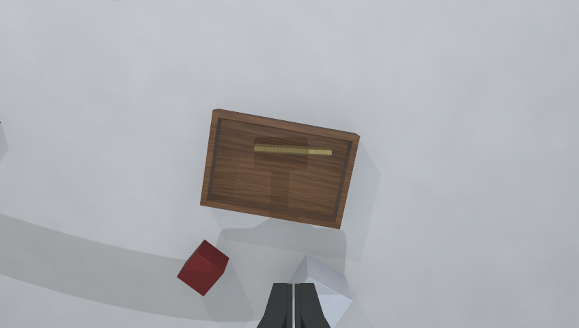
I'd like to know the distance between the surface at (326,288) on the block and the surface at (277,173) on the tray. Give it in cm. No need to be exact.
About 11 cm, straight-line.
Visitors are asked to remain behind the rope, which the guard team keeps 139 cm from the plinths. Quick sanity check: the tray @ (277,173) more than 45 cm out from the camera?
no
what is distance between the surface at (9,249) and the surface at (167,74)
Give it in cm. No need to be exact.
That's roughly 23 cm.
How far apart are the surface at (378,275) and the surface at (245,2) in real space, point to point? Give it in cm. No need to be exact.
Approximately 28 cm.
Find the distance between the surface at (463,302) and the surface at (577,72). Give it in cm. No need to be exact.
I'd say 23 cm.
